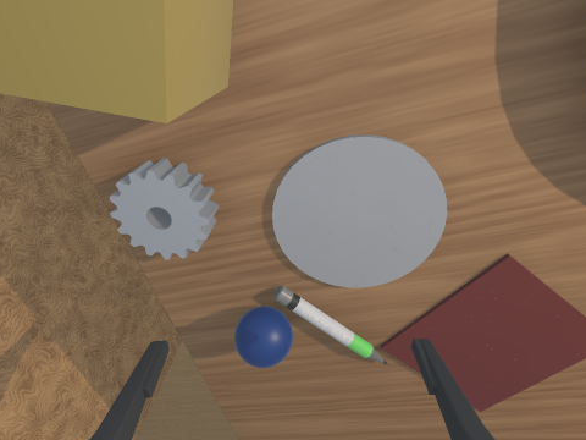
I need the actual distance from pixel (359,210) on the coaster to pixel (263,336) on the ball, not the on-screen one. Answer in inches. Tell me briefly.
They're about 3.9 in apart.
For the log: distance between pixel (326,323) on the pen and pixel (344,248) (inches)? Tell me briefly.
They're about 2.3 in apart.
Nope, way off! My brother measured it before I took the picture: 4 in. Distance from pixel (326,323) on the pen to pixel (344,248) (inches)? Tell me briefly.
4 in, as you mentioned.
